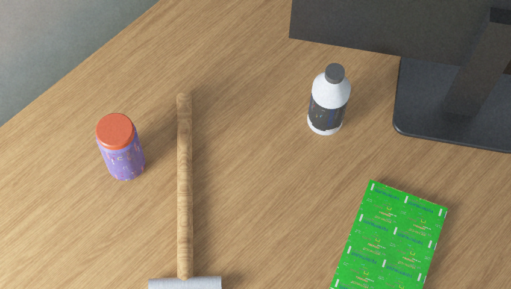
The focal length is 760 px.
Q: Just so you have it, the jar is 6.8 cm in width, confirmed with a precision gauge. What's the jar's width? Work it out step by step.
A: Physical span = 6.8 cm (from the question)
Answer: 6.8 cm
